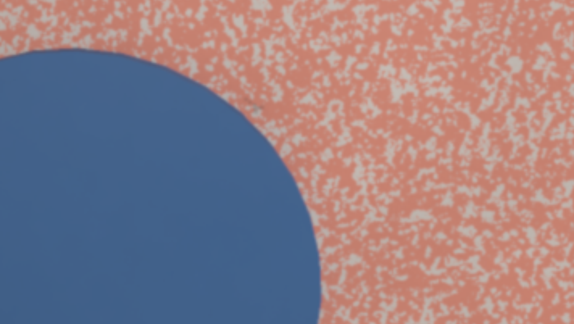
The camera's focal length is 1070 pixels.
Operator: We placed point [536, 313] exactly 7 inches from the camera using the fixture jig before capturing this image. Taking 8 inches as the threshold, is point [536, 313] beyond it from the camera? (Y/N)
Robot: N
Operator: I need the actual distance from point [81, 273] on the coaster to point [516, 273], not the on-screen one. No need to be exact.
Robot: 3 inches
